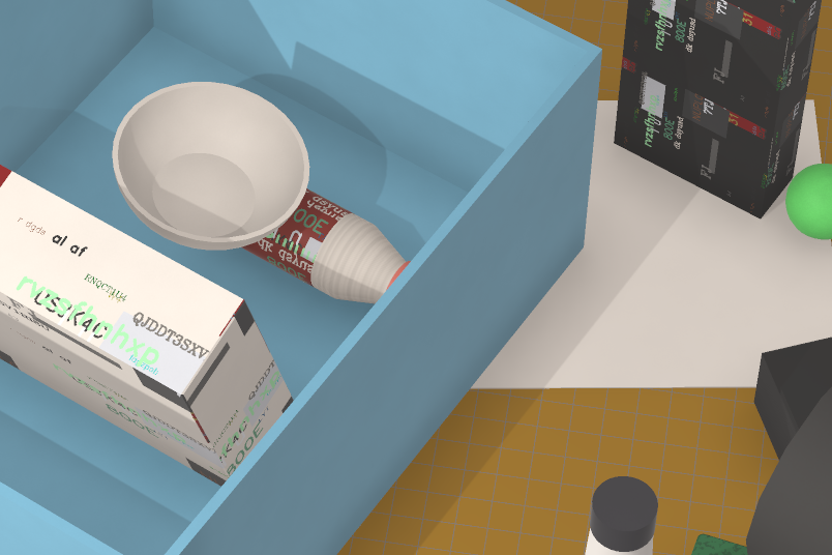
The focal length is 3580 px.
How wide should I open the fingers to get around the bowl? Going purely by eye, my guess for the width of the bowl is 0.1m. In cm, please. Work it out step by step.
Distance from the camera ≈ 194.5 cm
Edges: (114, 166), (308, 166)
Size in the image = 308 - 114 = 194 px
True size = distance from the camera * size in the image / focal length = 194.5 * 194 / 3580 = 10.5 cm
